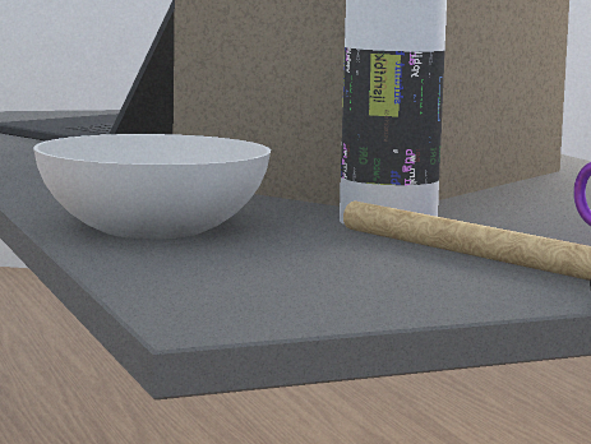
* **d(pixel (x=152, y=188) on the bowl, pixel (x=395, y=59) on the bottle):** 0.24 m
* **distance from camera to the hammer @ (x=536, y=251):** 1.02 m
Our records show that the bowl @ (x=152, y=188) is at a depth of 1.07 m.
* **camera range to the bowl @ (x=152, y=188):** 1.07 m
